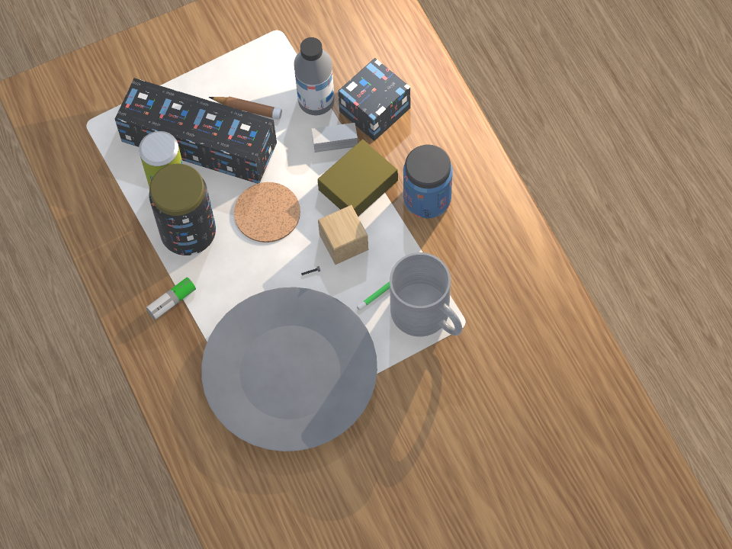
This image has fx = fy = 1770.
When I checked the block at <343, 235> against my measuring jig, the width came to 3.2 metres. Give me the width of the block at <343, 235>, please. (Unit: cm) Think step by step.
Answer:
3.2 metres can't be right, so I'll go by the picture.
Depth ≈ 240.6 cm
Endpoints: (324, 243), (362, 226)
Size in pixels = √((362 − 324)² + (243 − 226)²) = 42 px
True size = depth × size in pixels ÷ focal length = 240.6 × 42 ÷ 1770 = 5.7 cm
